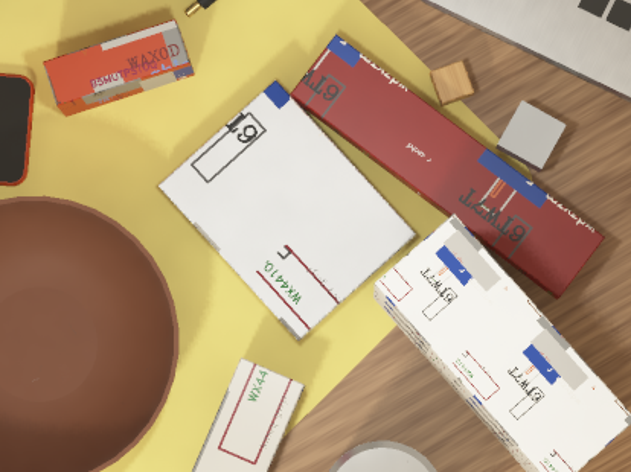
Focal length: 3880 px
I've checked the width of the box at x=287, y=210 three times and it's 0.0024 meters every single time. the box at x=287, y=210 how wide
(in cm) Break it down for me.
0.0024 meters can't be right, so I'll go by the picture.
Distance ≈ 237.1 cm
Edges: (216, 132), (356, 287)
Span in pixels = √((356 − 216)² + (287 − 132)²) = 209 px
Real span = distance × span in pixels / focal length = 237.1 × 209 / 3880 = 12.8 cm
